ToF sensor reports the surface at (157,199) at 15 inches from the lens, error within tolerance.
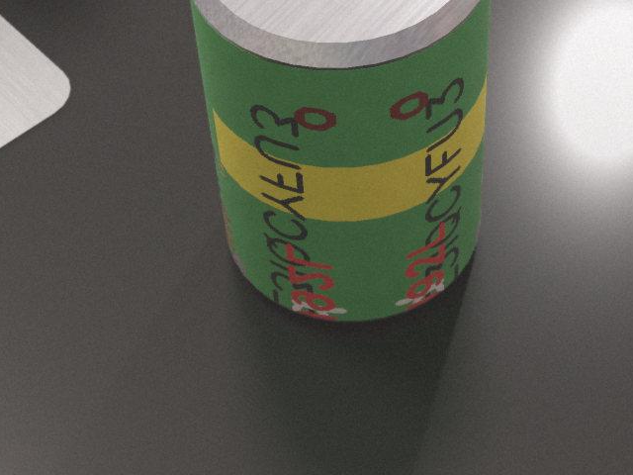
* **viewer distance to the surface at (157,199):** 15 inches.
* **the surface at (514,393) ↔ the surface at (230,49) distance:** 4 inches.
